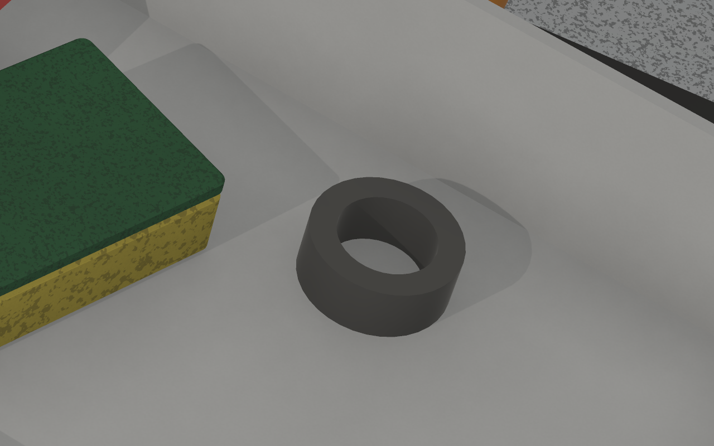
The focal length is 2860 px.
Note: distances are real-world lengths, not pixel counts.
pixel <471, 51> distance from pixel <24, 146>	142 millimetres
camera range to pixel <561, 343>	884 millimetres
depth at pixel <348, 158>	919 millimetres
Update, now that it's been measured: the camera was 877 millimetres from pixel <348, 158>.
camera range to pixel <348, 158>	877 millimetres
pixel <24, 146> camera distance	807 millimetres
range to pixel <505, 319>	845 millimetres
